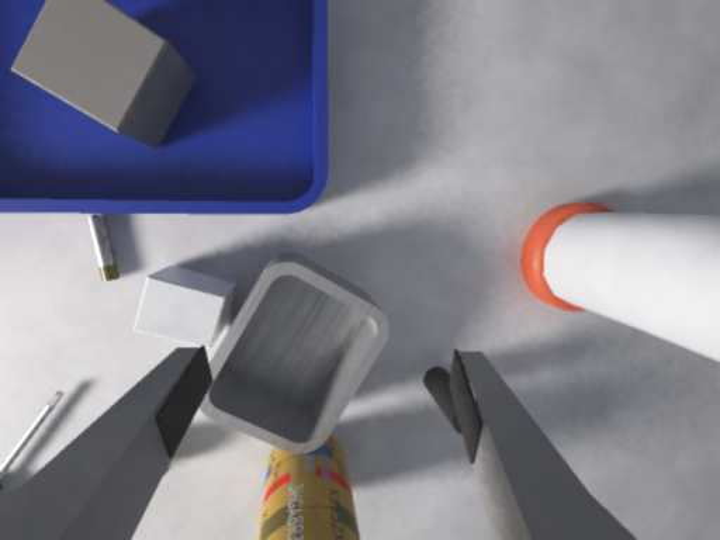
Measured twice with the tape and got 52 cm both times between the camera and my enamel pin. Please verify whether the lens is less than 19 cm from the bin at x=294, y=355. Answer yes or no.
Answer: no
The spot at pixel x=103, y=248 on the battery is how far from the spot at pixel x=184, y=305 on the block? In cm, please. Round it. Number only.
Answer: 8
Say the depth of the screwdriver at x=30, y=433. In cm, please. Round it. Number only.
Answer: 26
